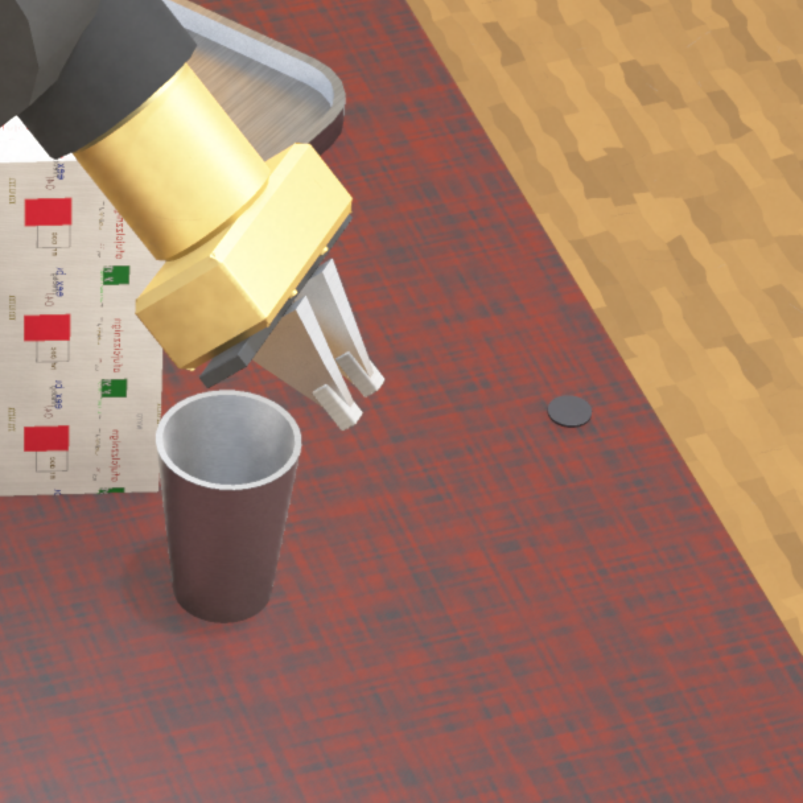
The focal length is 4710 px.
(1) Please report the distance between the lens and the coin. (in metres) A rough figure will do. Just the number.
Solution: 2.3
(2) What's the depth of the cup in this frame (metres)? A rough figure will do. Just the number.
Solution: 2.1
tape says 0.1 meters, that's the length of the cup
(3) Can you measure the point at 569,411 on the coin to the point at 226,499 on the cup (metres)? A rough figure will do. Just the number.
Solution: 0.2
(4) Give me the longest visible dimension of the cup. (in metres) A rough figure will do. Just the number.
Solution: 0.1
